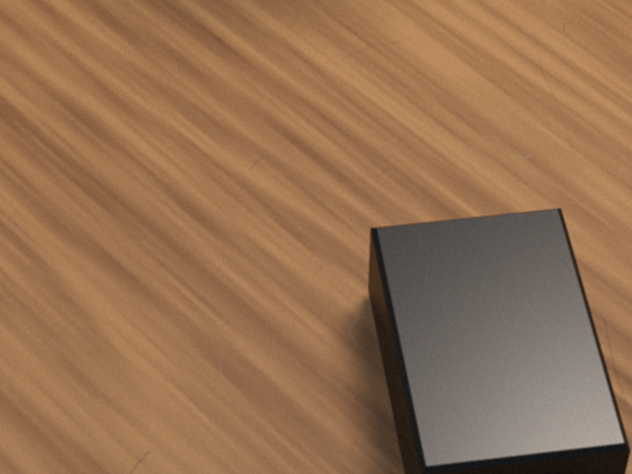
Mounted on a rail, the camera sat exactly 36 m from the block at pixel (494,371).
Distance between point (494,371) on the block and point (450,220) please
3.7 centimetres

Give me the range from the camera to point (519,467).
34.7 centimetres

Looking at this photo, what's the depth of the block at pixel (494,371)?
That 36 m doesn't fit this picture. I'd estimate 35.8 centimetres.

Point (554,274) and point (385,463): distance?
4.9 centimetres

